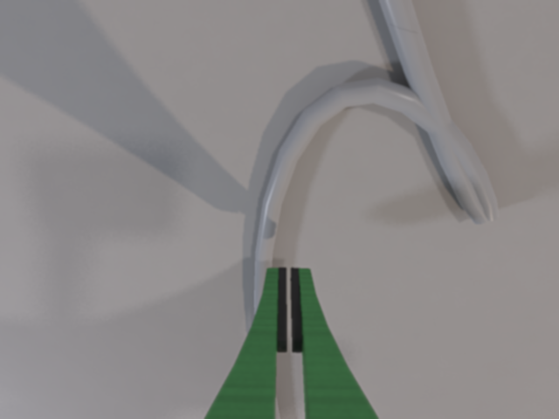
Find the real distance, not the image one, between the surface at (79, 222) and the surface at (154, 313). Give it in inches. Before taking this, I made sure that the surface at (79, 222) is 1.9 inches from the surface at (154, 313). 1.9
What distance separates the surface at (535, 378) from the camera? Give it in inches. 5.3
